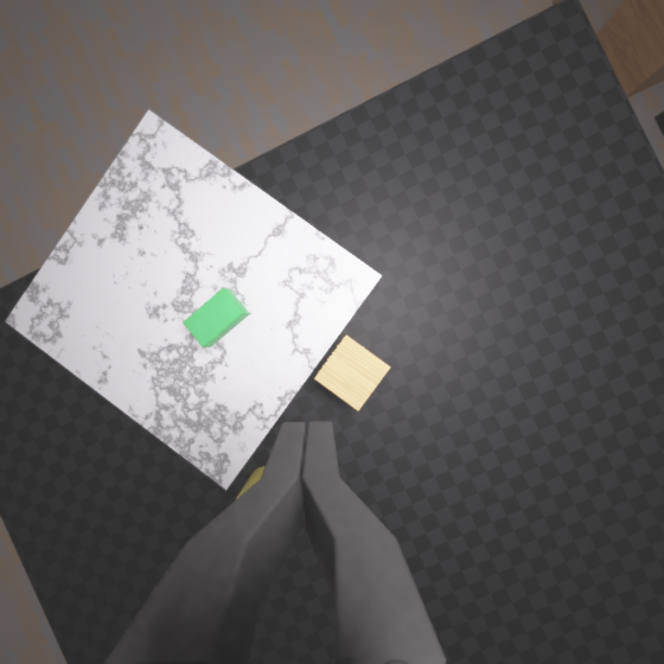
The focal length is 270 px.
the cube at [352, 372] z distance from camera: 30 centimetres
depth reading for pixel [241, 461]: 36 centimetres
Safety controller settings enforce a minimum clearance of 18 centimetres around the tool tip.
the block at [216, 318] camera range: 34 centimetres
